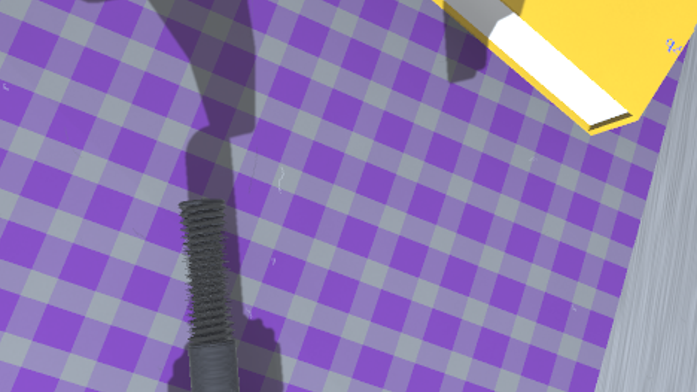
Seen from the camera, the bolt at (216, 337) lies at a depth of 18.6cm.
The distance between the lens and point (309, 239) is 21.4cm.
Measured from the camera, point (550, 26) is 21.2cm away.
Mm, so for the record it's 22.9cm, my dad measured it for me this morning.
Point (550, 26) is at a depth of 22.9cm.
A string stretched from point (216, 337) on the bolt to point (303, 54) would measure 9cm.
